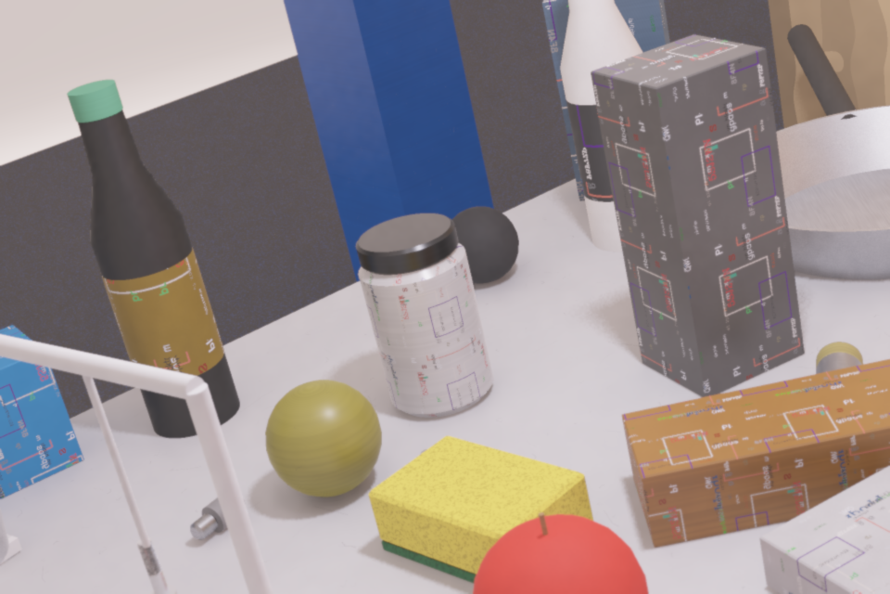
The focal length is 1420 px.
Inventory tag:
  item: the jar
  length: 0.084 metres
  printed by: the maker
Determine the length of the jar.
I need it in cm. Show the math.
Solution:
True size = 8.4 cm (given)
Answer: 8.4 cm
